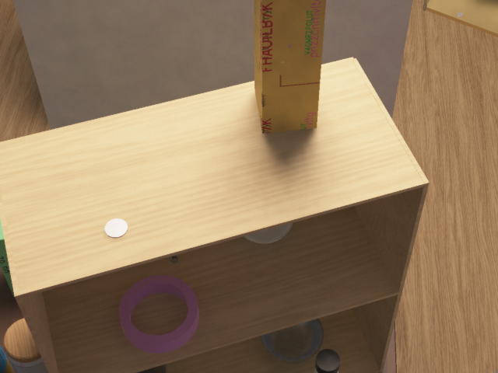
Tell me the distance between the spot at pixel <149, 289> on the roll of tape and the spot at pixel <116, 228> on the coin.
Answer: Roughly 22.5 cm
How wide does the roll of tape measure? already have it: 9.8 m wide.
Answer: 9.8 m can't be right. It looks like about 9.8 cm.
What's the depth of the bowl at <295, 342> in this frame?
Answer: Roughly 131.4 cm
